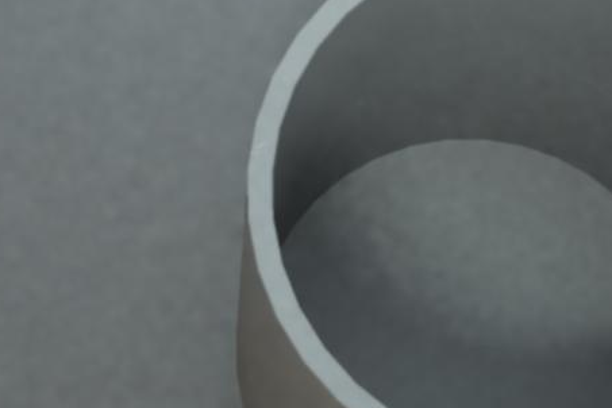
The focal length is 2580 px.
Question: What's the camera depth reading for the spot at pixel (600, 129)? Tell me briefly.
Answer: Looks like 0.39m.

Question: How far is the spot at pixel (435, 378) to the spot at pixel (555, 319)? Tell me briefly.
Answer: Looks like 0.021m.

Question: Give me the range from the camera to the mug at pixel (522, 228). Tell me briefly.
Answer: It's roughly 0.407m from the lens.

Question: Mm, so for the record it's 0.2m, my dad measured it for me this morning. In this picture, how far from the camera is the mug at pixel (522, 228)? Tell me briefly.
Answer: That's 0.2m.

